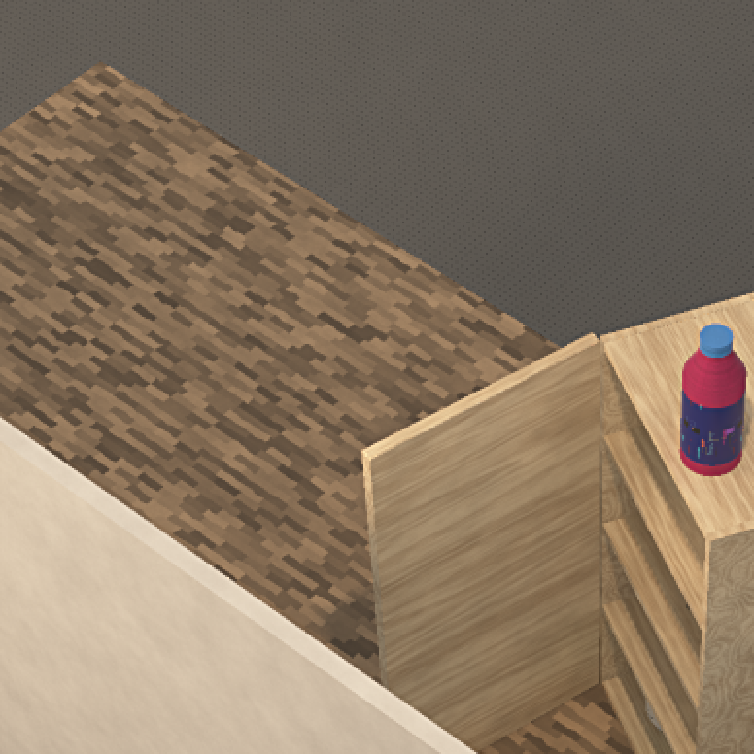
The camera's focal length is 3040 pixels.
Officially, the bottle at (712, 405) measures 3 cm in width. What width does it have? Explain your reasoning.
True span ≈ 3.0 cm, as given
Answer: 3.0 cm
